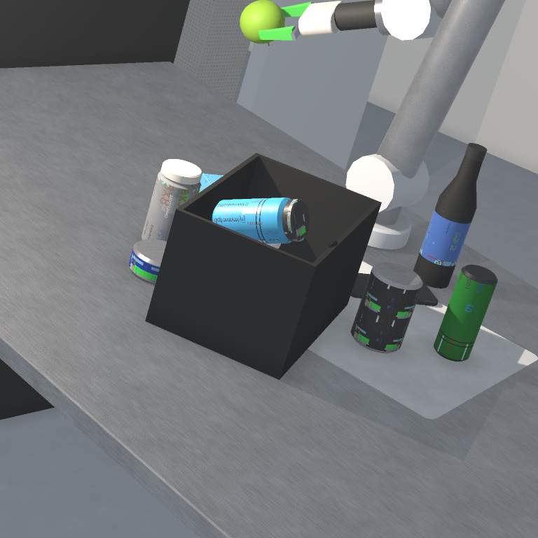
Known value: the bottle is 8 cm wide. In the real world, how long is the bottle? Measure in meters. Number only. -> 0.33
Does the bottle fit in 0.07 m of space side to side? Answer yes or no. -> no
